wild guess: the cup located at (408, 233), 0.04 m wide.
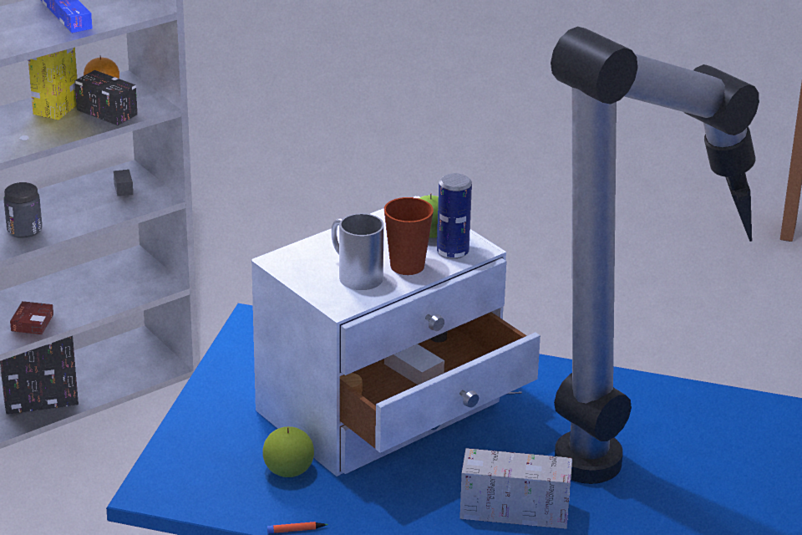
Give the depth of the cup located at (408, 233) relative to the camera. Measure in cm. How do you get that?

True size ≈ 6.6 cm
Edge pixels: (387, 236), (428, 236)
Size in pixels = 428 - 387 = 41 px
Focal length ≈ 1990 px
Depth = focal length · true size / size in pixels = 1990 · 6.6 / 41 = 320.3 cm
